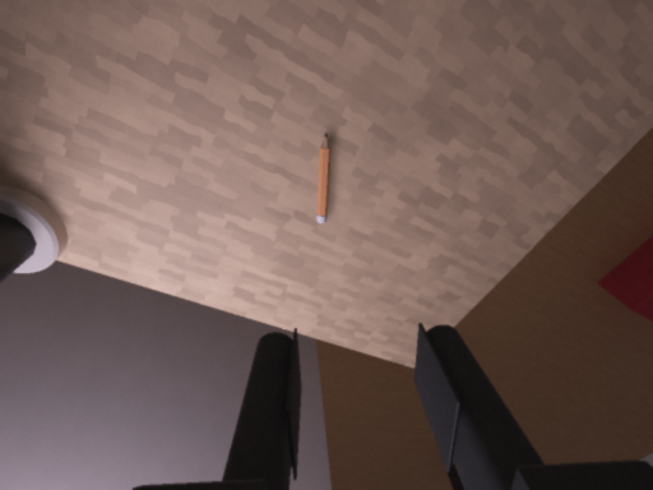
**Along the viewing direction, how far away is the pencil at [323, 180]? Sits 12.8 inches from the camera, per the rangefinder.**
12.8 inches

